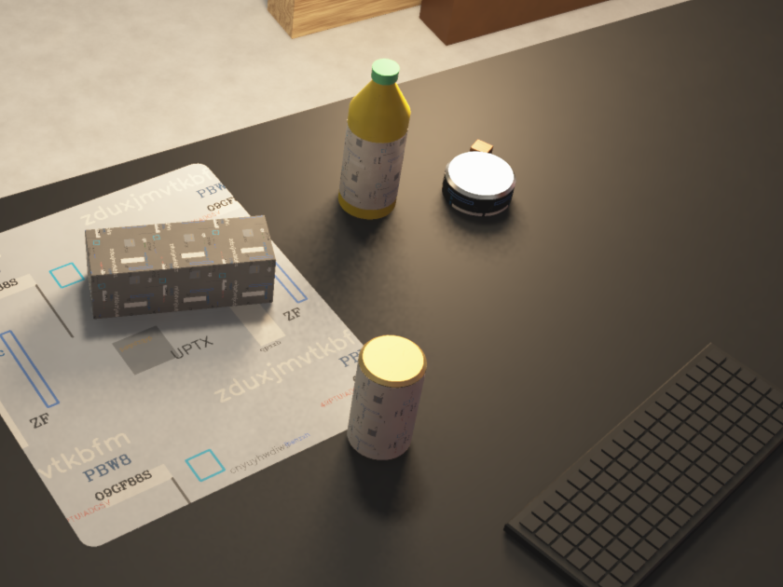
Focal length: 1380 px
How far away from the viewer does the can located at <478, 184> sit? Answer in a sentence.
The distance between the lens and the can located at <478, 184> is 1.63 m.

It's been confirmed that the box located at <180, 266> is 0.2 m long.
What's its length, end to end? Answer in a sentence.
Along its longest axis, the box located at <180, 266> measures 0.2 m.

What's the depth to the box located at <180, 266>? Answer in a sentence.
The box located at <180, 266> sits 1.47 m from the camera.

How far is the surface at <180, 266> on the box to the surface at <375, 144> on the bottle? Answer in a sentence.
The 3D distance between the surface at <180, 266> on the box and the surface at <375, 144> on the bottle comes to 0.27 m.

